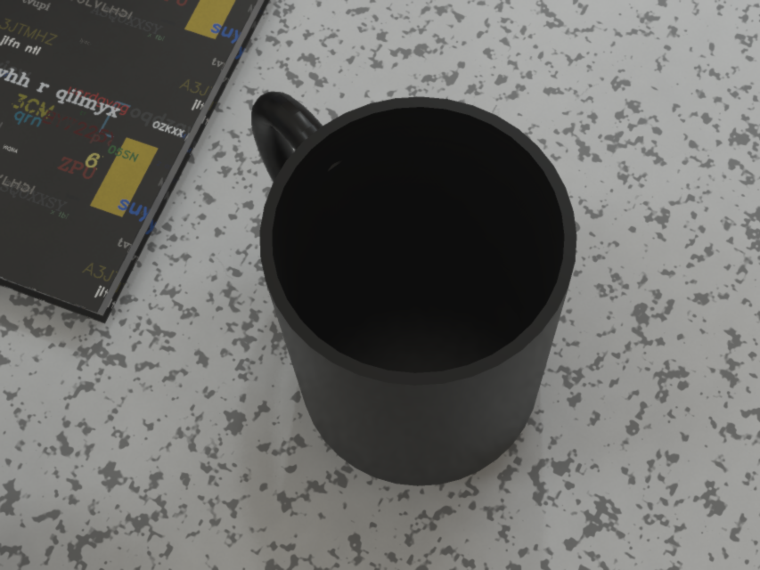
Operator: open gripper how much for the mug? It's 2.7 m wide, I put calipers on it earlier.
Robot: I think there's been a mix-up: it looks like 0.072 m, not 2.7 m.
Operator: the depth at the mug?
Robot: 0.393 m.
